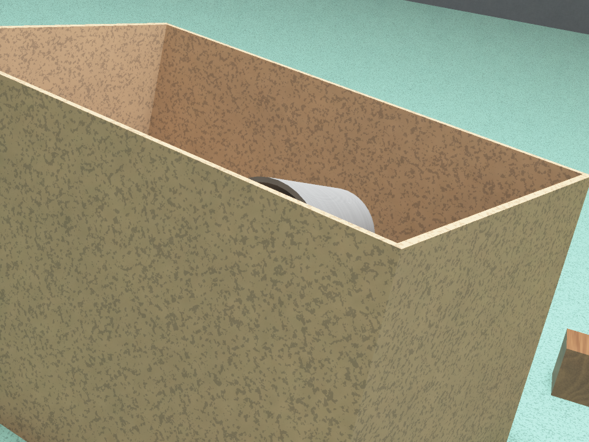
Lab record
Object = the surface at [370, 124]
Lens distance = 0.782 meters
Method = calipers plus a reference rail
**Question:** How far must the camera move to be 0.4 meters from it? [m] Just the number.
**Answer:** 0.382

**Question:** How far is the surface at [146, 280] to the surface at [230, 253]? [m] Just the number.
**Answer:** 0.063

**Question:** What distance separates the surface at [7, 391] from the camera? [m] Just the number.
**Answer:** 0.669

